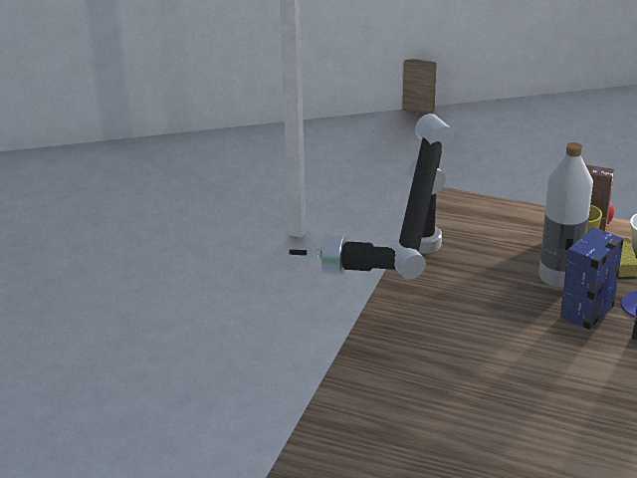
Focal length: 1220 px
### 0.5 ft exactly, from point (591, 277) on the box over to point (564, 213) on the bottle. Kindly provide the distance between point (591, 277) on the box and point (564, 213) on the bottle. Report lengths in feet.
0.5 ft

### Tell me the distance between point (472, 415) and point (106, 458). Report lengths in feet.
5 ft

